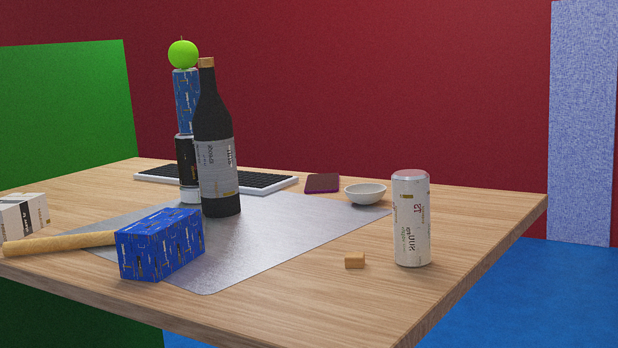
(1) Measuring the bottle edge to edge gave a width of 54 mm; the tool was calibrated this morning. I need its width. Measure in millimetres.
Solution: No need to estimate: it's 54 mm.
